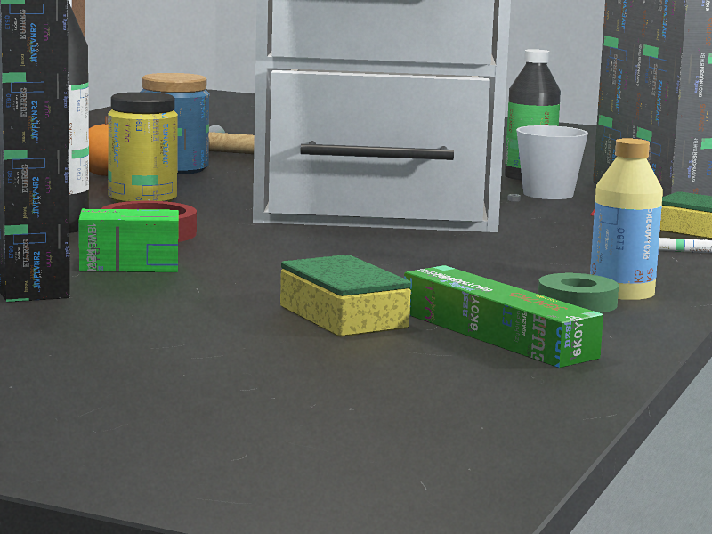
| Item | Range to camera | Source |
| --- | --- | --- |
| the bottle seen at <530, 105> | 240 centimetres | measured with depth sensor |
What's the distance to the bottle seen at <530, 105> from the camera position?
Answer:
240 centimetres.
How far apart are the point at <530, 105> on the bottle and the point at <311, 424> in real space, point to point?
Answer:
I get 115.1 centimetres.
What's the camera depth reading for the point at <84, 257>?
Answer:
The depth is 180.8 centimetres.
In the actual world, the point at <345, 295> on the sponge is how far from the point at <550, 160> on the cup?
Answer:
76.1 centimetres
